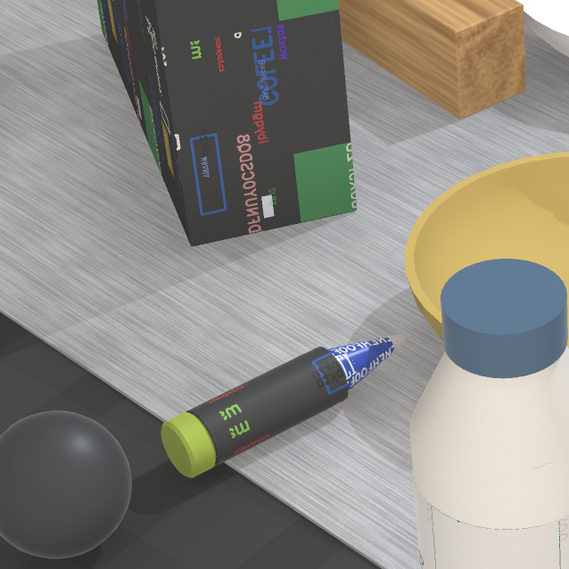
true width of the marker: 0.7 inches.
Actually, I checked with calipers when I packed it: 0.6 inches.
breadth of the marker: 0.6 inches.
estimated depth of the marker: 22 inches.
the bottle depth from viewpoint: 17.4 inches.
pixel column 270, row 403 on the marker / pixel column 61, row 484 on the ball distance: 2.5 inches.
